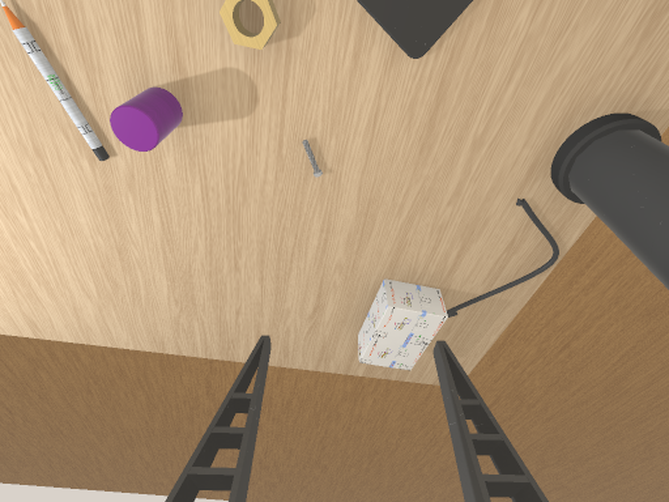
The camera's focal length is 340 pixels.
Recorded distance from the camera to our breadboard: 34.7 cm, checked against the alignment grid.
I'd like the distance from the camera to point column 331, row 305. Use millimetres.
502 millimetres
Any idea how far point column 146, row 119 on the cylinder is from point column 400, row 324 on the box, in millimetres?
358 millimetres
